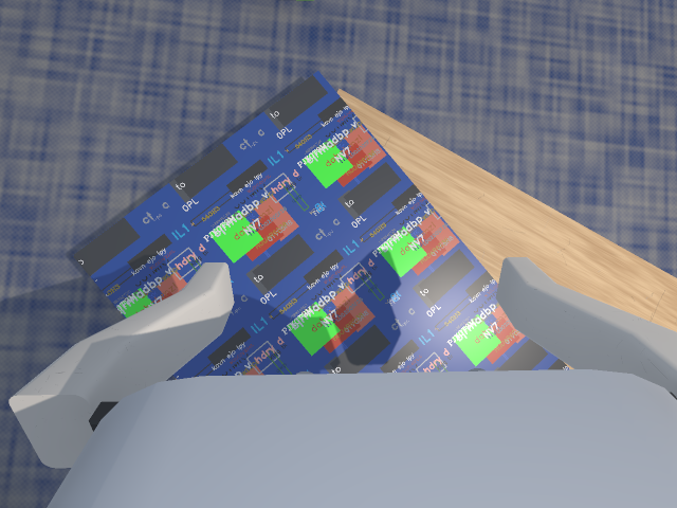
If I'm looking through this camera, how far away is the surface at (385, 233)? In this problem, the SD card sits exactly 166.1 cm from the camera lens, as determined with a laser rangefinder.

22 cm.

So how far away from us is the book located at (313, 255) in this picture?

21.4 cm.

